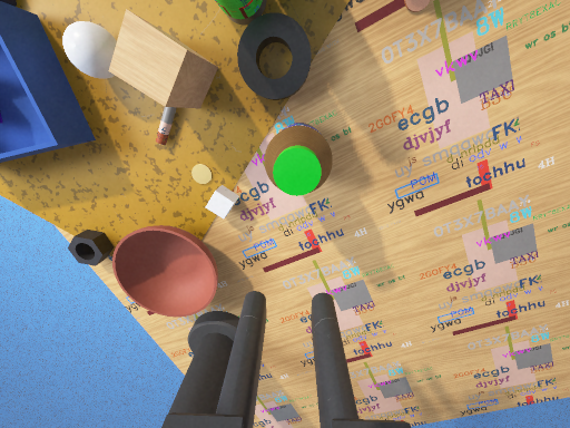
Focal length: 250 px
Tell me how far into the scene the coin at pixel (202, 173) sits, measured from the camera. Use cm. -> 27.7 centimeters
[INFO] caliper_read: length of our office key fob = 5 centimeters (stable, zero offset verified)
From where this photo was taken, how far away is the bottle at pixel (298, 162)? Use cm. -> 15 centimeters
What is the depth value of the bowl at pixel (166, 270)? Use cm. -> 32.8 centimeters
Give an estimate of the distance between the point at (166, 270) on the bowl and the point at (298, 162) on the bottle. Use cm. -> 26.5 centimeters
